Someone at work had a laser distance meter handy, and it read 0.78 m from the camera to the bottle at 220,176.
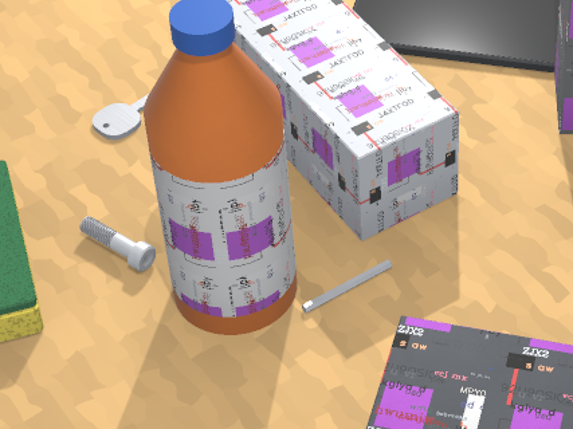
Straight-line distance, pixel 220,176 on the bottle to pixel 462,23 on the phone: 0.301 m.
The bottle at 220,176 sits 0.78 m from the camera.
